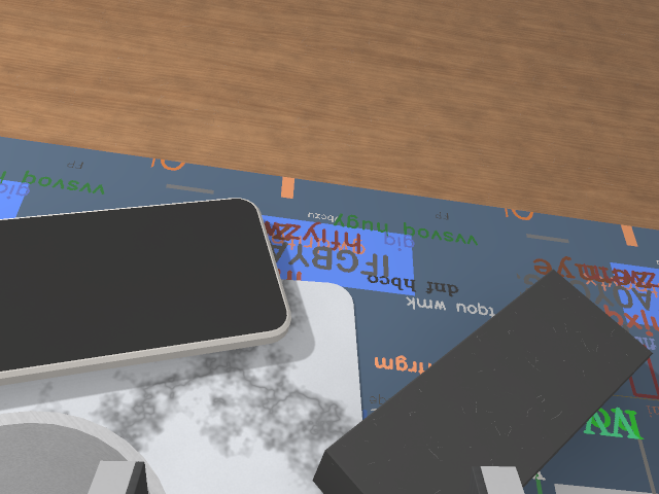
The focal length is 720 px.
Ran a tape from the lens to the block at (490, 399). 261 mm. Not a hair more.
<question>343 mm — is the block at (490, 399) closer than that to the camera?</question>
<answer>Yes.</answer>
